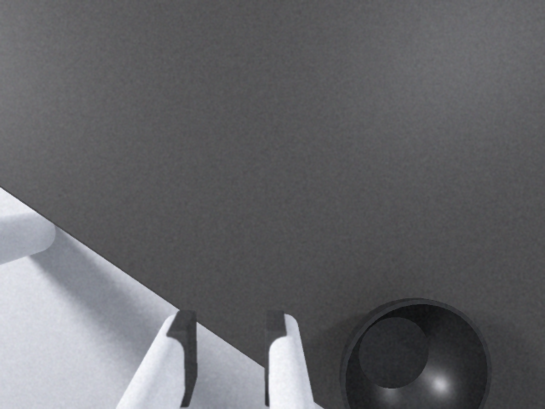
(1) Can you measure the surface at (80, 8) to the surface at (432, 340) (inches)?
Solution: about 13.2 inches
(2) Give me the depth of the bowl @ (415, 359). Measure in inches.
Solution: about 10.9 inches
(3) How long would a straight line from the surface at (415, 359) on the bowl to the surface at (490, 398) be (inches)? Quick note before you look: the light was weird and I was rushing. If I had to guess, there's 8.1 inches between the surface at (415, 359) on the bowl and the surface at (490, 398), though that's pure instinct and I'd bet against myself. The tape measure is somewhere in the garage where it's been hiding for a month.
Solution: about 2.9 inches
